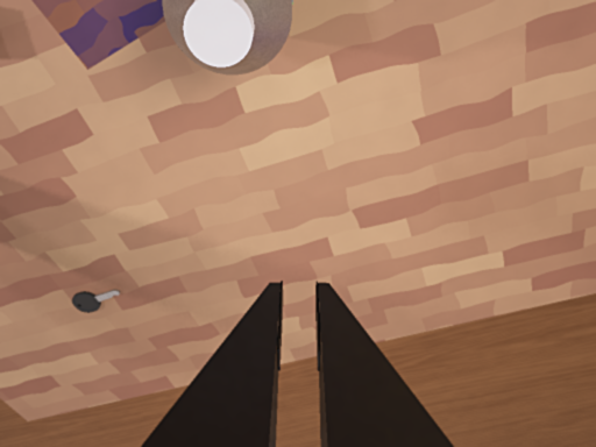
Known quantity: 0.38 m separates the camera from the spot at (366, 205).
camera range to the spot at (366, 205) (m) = 0.38
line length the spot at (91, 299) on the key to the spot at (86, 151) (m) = 0.15
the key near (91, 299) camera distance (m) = 0.432
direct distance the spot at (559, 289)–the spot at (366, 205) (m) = 0.207
